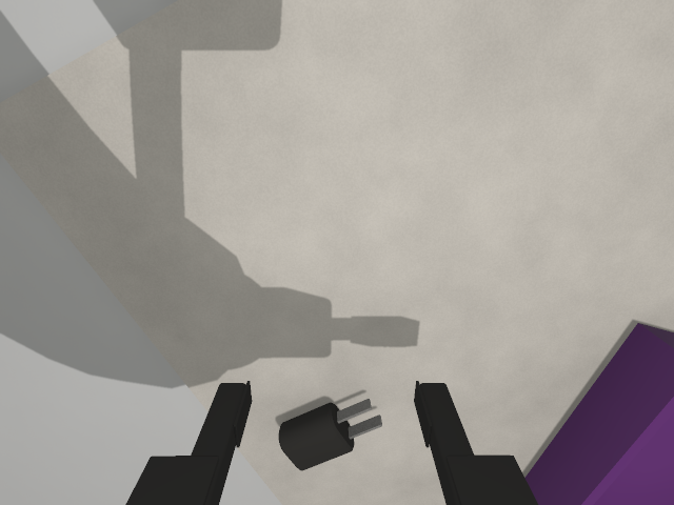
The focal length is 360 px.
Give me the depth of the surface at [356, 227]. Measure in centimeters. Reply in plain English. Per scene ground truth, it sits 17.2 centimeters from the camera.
You said it's 17.2 centimeters.
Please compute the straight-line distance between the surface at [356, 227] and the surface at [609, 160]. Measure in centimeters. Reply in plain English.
11.7 centimeters
